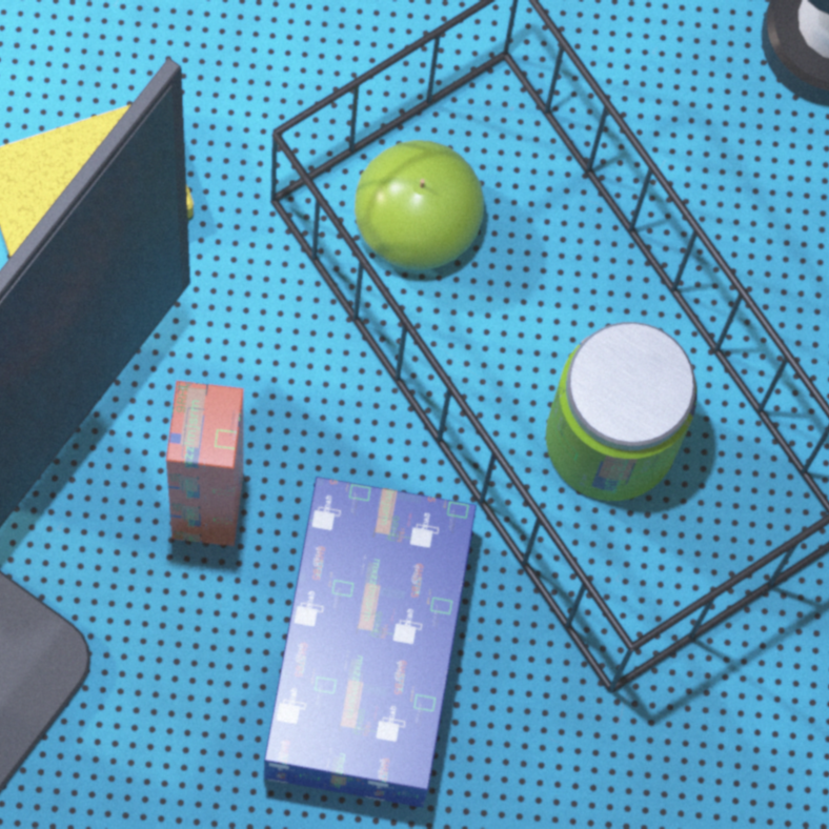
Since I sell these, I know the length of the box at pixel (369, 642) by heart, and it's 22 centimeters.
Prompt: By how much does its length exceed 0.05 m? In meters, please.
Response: 0.17 m.

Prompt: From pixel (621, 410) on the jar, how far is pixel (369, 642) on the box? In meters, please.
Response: 0.24 m.

